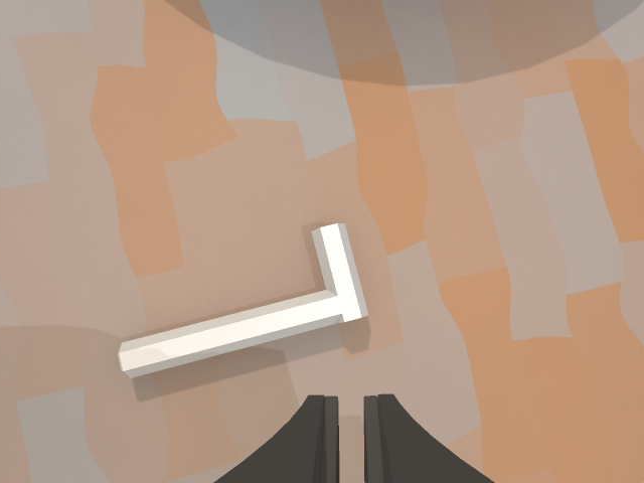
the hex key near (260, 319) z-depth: 12.3cm.
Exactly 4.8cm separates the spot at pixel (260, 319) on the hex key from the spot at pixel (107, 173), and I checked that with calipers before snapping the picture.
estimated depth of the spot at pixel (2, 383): 12.7cm.
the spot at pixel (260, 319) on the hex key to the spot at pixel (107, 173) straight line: 4.8cm.
